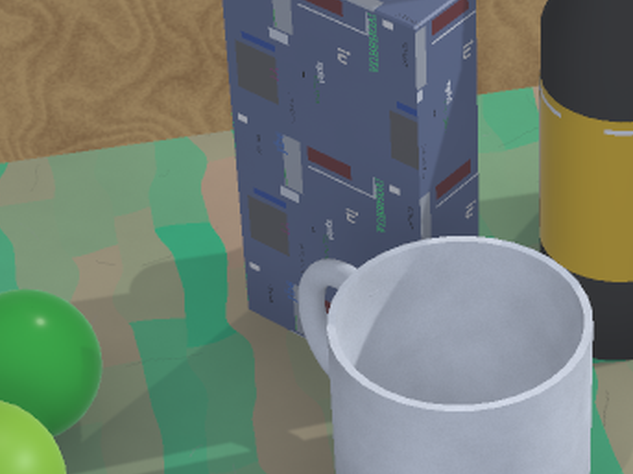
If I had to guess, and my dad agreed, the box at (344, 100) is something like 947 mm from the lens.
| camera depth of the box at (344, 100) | 959 mm. |
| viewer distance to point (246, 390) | 1033 mm. |
